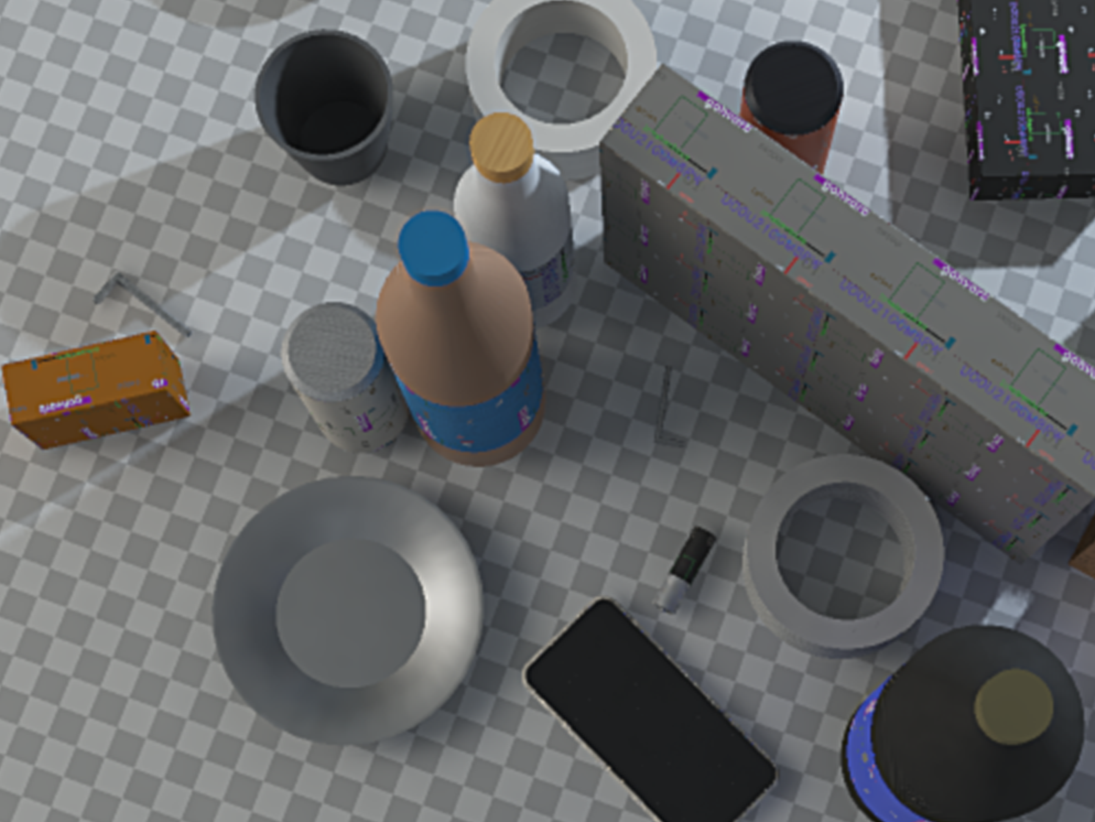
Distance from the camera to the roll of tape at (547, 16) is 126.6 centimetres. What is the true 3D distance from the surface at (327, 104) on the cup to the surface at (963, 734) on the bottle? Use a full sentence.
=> Taking depth into account, the surface at (327, 104) on the cup and the surface at (963, 734) on the bottle are 57.5 centimetres apart.
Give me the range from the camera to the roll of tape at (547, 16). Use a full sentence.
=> The range from the camera to the roll of tape at (547, 16) is 126.6 centimetres.
